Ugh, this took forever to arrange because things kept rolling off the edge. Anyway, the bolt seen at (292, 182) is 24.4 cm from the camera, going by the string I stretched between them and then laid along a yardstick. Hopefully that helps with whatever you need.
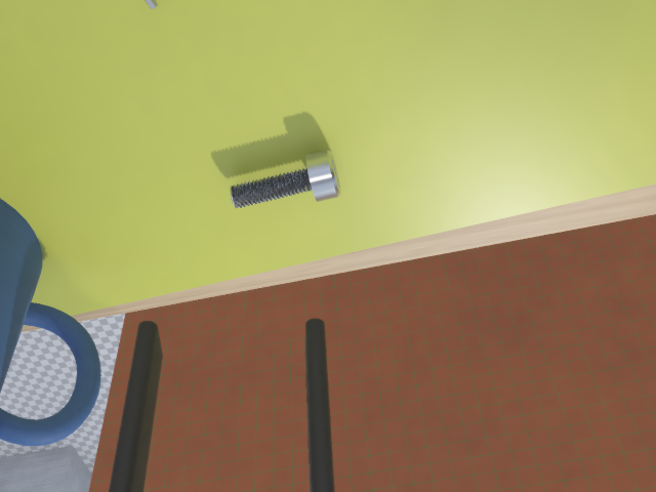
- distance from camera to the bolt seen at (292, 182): 24.4 cm
